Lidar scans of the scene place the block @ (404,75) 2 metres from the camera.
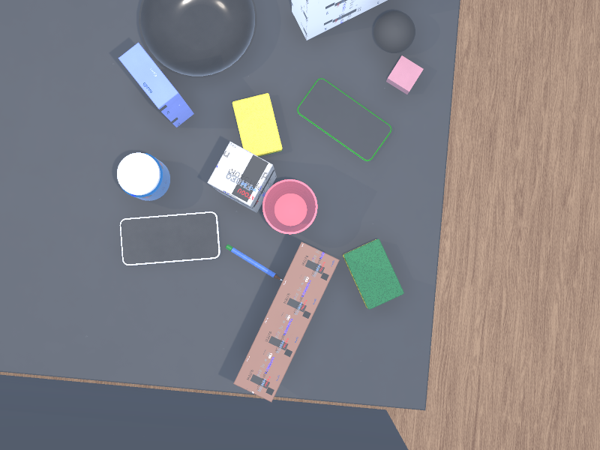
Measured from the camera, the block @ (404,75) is 2 metres away.
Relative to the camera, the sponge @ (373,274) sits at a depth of 1.97 metres.
